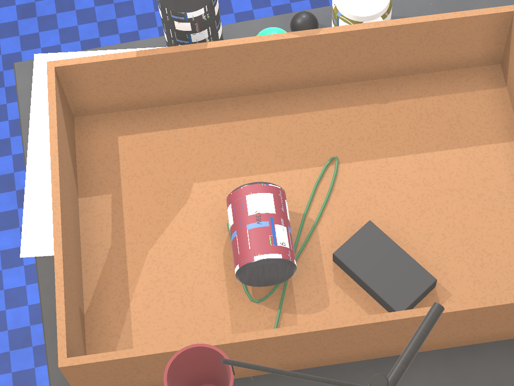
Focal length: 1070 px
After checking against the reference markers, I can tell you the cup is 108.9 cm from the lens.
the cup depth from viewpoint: 108.9 cm.
